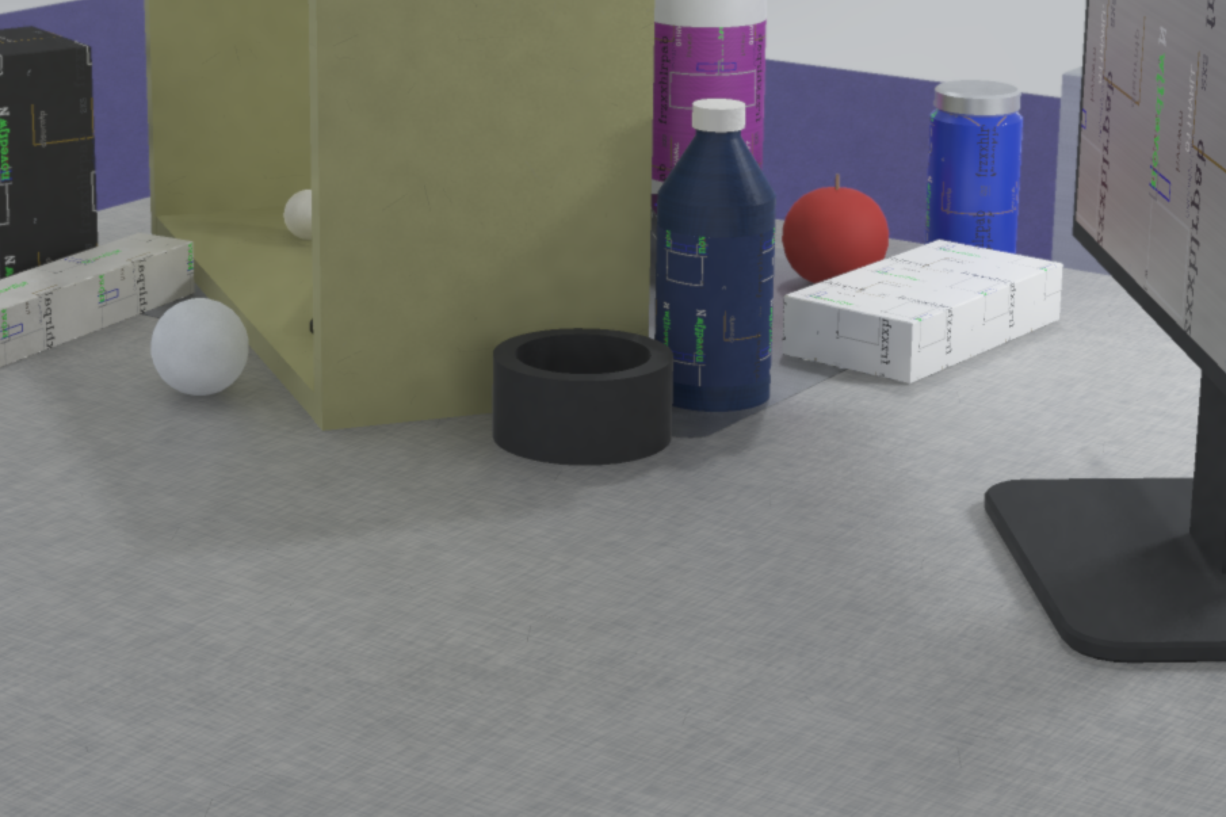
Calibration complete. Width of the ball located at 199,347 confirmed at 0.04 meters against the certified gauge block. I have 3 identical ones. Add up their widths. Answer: 0.12 meters.
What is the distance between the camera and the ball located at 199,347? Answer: About 1.11 meters.
